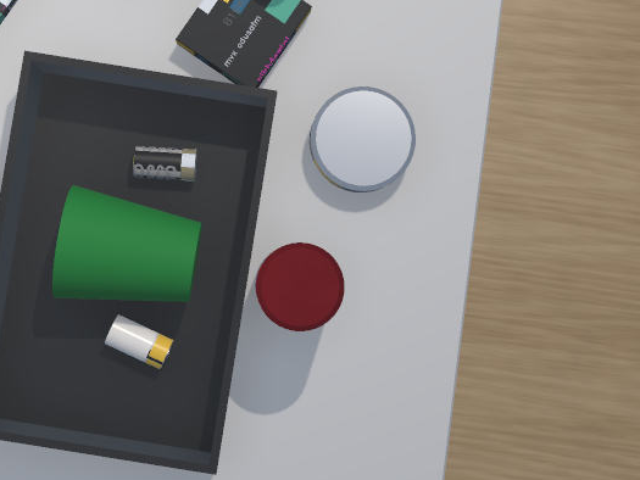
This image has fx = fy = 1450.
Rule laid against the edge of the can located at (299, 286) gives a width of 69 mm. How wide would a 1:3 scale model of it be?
23 mm
